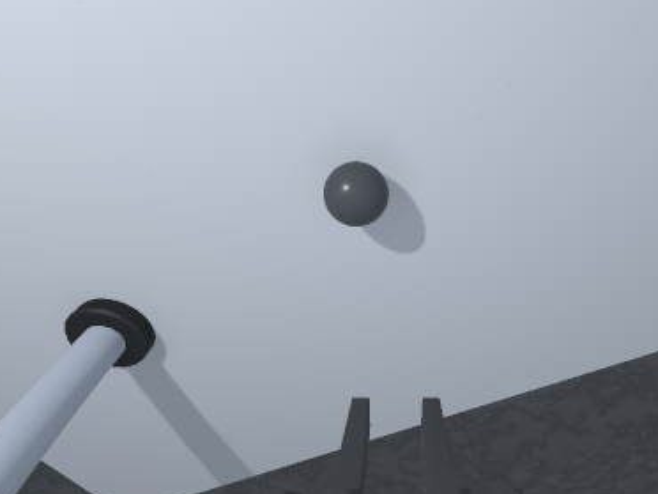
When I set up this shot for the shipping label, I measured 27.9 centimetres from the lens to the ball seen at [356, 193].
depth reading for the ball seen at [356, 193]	27.9 centimetres
